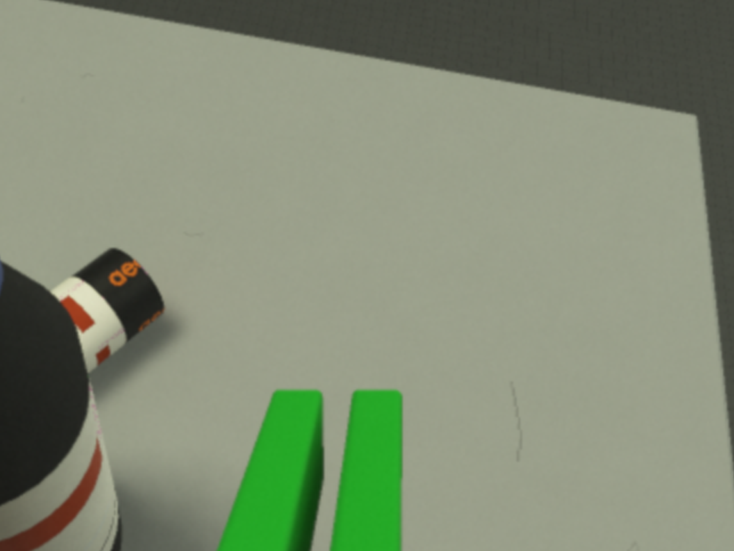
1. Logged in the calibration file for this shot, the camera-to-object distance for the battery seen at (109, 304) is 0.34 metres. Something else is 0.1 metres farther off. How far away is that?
0.44 metres
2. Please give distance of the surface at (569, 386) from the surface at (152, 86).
approx. 0.218 metres
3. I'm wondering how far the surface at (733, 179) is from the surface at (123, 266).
approx. 1.557 metres
